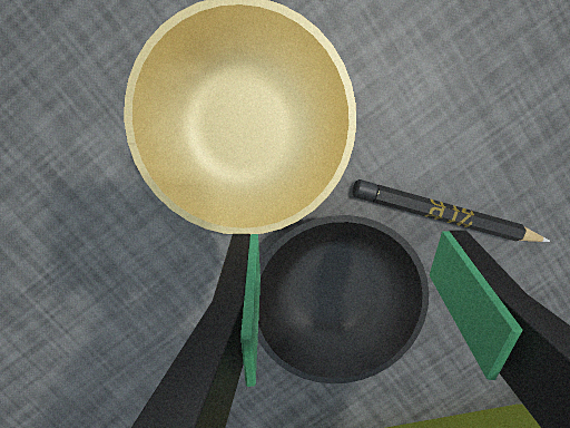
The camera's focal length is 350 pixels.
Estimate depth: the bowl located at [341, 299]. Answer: 17.6 cm.
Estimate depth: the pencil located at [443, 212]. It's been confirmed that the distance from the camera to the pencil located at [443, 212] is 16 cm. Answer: That's given as 16 cm.
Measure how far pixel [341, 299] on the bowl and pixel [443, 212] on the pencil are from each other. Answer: It comes to 6.3 cm.
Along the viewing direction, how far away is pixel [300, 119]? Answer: The depth is 15.3 cm.
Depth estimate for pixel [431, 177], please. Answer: Depth: 16.5 cm.
